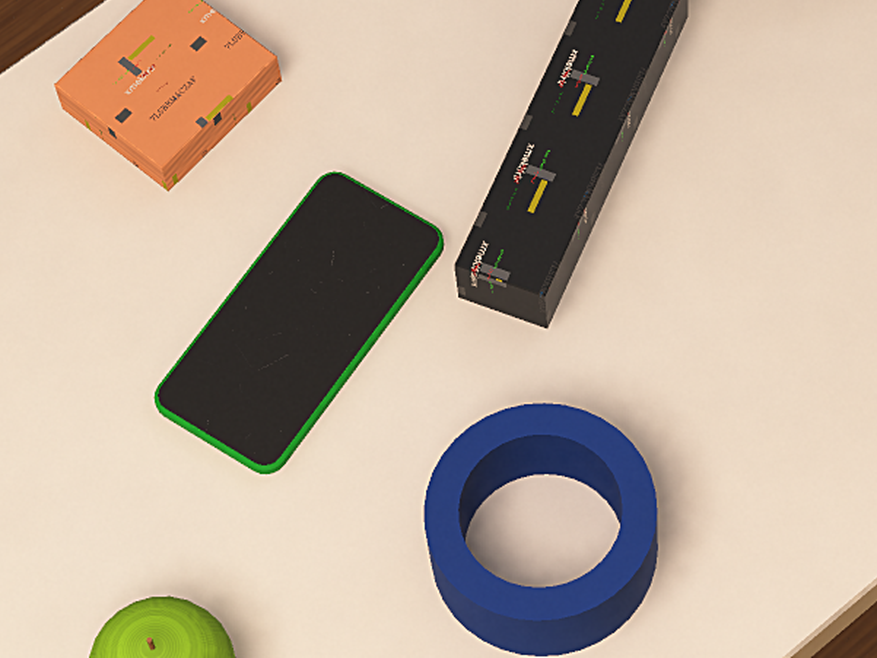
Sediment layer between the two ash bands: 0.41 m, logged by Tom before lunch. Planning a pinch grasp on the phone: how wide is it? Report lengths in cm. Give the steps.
Distance from the camera ≈ 160.4 cm
Opposite edges: (241, 277), (358, 365)
Size in pixels = sqrt((358 - 241)^2 + (365 - 277)^2) = 146 px
Focal length ≈ 3270 px
True size = distance from the camera * size in pixels / focal length = 160.4 * 146 / 3270 = 7.2 cm
